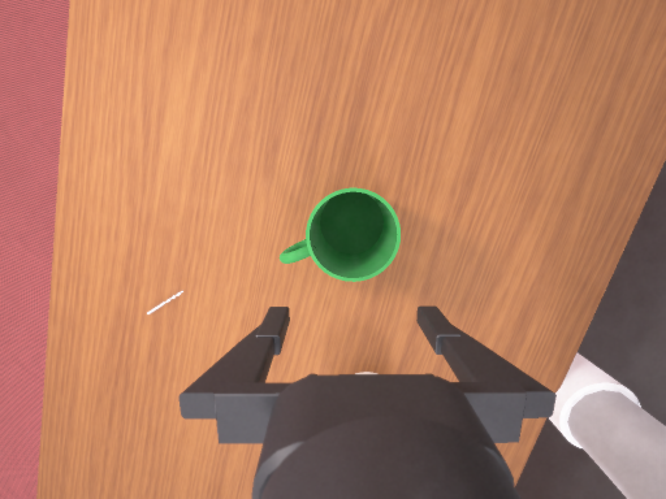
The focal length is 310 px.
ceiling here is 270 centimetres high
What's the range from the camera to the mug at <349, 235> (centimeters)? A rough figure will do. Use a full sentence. Seen from the camera, the mug at <349, 235> lies at a depth of 34 centimetres.
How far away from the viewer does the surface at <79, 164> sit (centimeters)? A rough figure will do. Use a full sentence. Along the camera's viewing axis, the surface at <79, 164> is 35 centimetres out.
